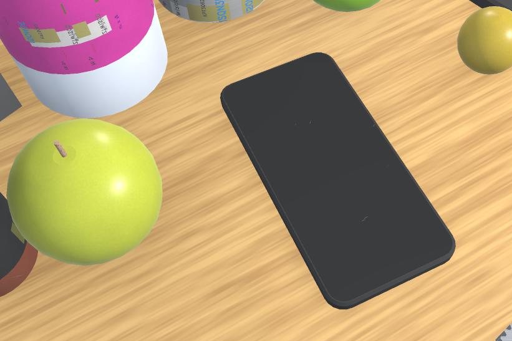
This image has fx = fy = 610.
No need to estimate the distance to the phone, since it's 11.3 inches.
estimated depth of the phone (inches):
11.3
